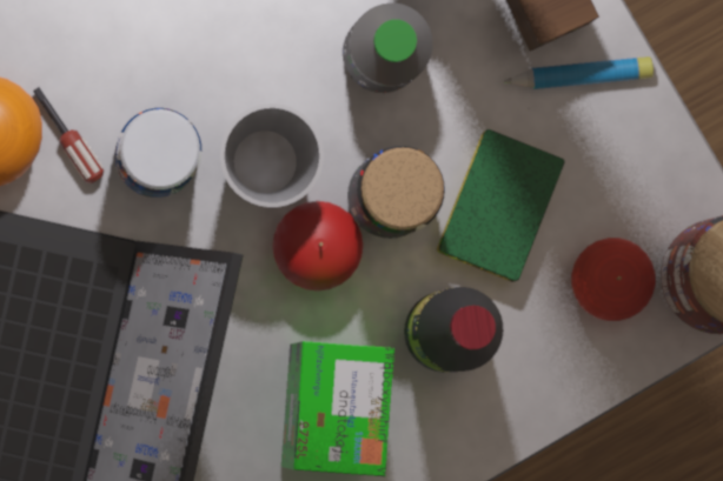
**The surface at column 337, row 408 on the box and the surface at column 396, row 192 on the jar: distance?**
0.17 m

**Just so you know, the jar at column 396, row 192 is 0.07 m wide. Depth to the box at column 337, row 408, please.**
3.28 m

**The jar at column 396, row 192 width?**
0.07 m

